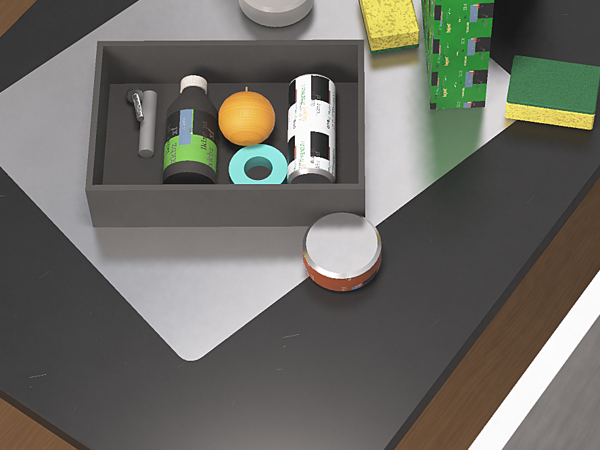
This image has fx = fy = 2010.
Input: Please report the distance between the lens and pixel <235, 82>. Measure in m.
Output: 2.32 metres.
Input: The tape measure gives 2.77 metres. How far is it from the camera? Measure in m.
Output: 2.77 metres.
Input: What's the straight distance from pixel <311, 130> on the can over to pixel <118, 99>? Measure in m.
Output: 0.29 metres.
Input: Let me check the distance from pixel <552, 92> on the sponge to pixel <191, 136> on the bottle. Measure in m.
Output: 0.49 metres.
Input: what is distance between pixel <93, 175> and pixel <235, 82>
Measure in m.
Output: 0.28 metres.
